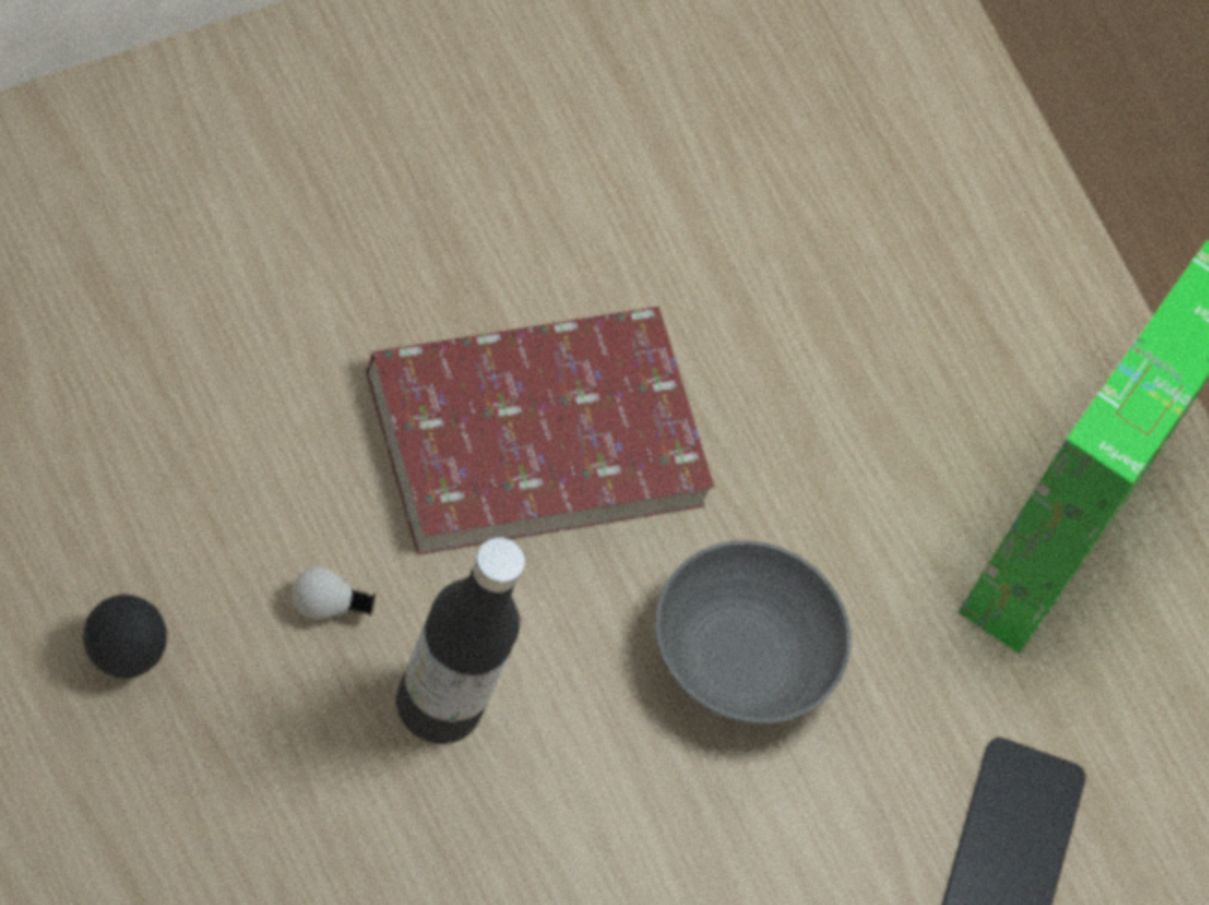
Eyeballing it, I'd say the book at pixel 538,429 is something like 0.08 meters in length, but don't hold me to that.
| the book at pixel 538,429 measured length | 0.22 meters |
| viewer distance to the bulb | 3.55 meters |
